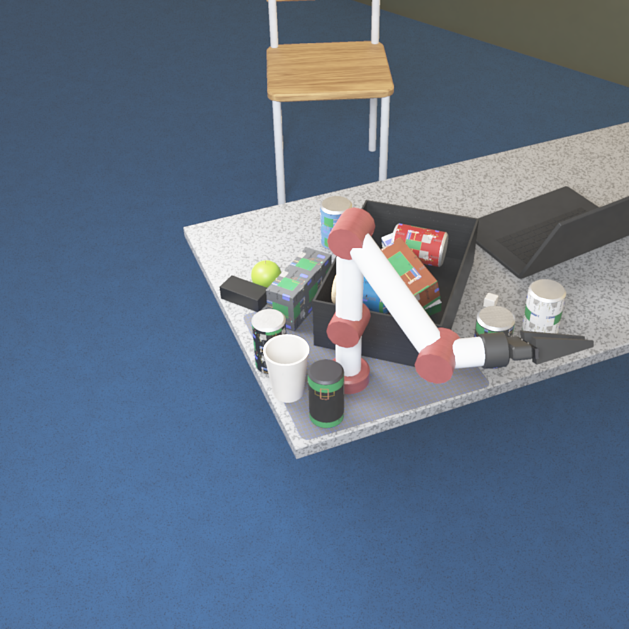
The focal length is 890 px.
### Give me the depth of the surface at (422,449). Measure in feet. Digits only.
7.9

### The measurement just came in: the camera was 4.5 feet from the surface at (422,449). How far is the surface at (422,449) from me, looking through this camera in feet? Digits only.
4.5

